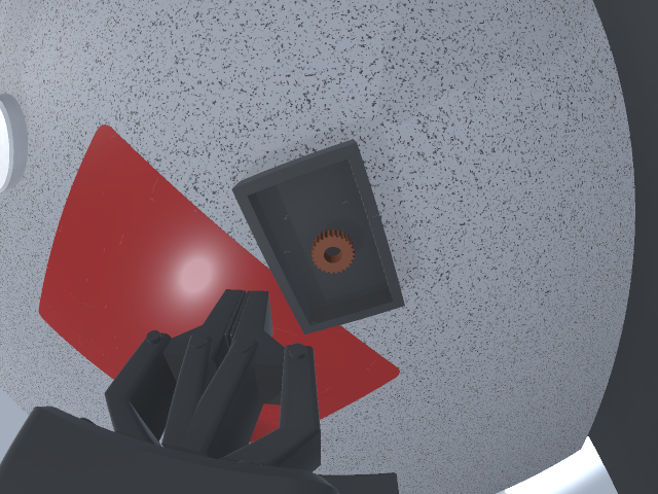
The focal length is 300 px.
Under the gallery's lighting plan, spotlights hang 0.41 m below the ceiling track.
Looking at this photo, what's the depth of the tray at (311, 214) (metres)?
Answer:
0.188 m
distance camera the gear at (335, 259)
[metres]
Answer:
0.195 m
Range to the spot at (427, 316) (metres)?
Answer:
0.23 m
